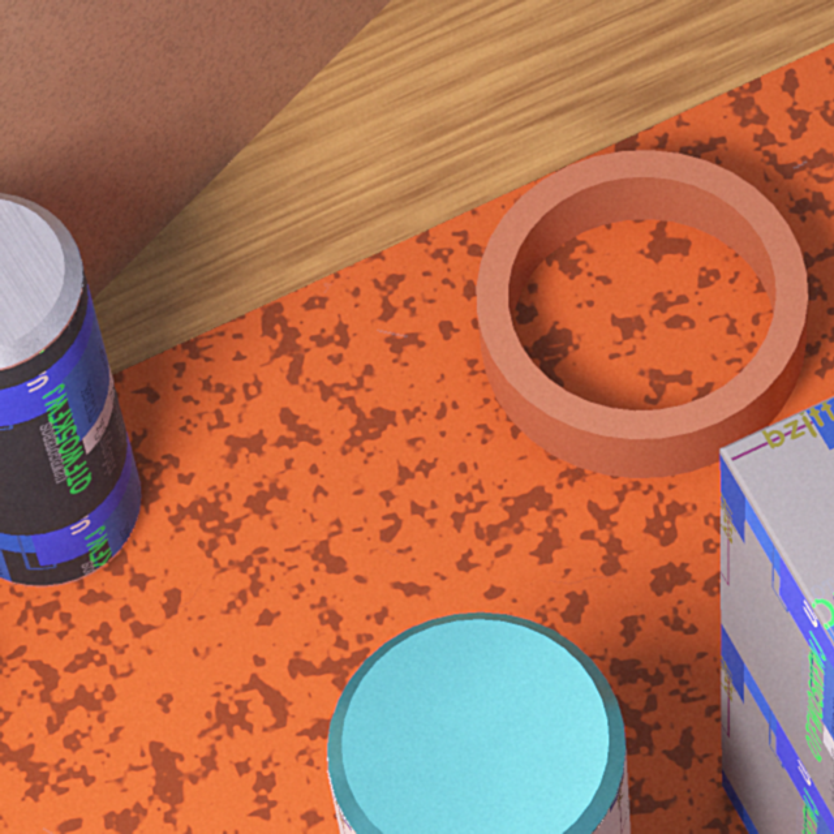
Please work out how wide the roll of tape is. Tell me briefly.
Measured across, the roll of tape comes to 0.09 meters.

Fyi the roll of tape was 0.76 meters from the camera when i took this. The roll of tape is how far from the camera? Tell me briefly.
Relative to the camera, the roll of tape sits at a depth of 0.76 meters.

